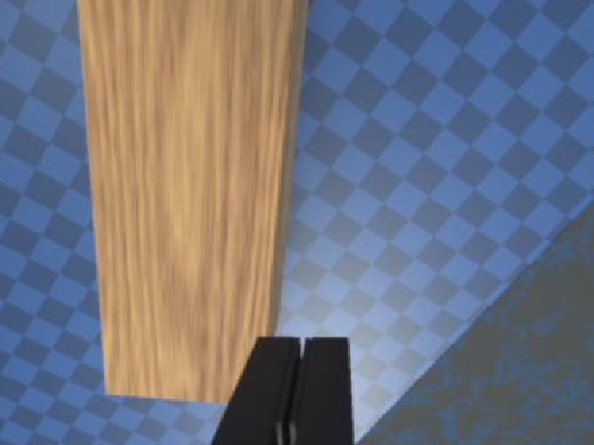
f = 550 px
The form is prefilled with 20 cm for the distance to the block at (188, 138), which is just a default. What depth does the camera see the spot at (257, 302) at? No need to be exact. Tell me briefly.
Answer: 15 cm.
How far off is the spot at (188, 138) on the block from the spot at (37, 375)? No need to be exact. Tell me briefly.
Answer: I'd say 14 cm.
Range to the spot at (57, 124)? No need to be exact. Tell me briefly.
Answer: Maybe 18 cm.
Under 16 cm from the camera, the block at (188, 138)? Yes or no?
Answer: Yes.
